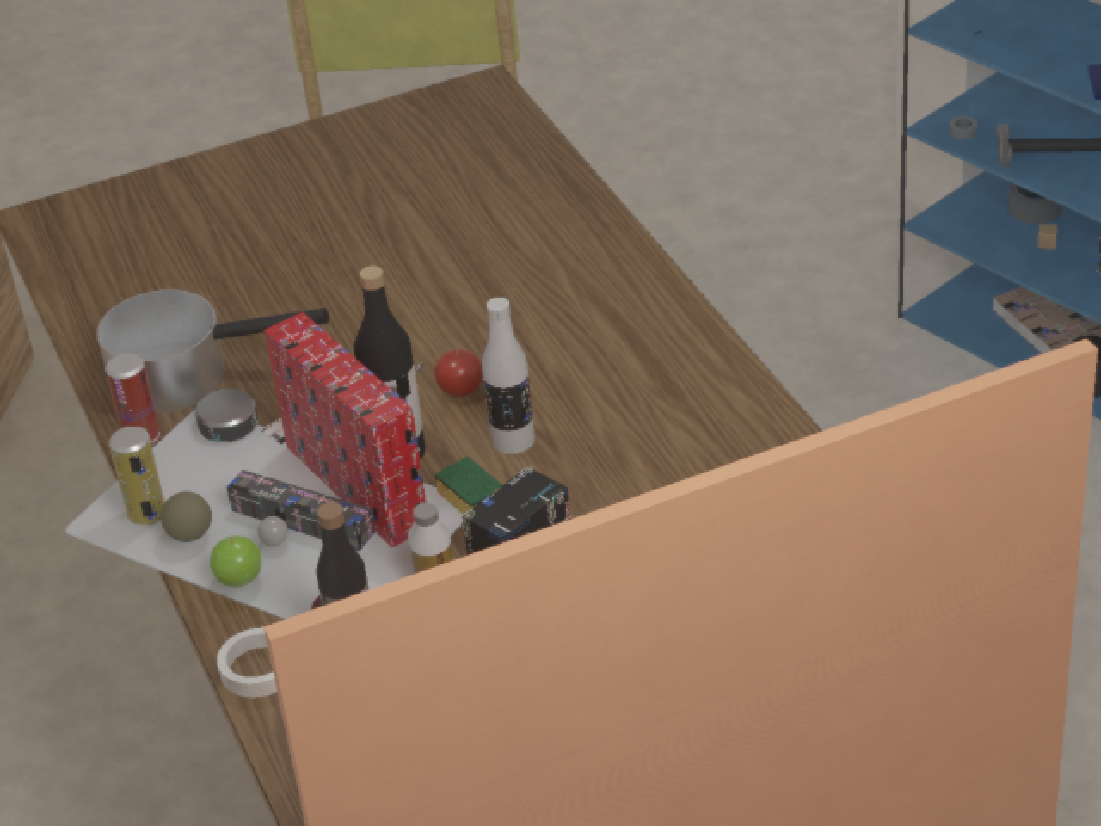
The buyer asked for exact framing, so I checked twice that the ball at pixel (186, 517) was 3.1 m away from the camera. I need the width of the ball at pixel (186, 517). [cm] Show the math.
Depth = 310.0 cm, as given
Edge pixels: (160, 517), (210, 517)
Span in pixels = 210 − 160 = 50 px
Focal length ≈ 2340 px
True span = depth × span in pixels / focal length = 310.0 × 50 / 2340 = 6.6 cm
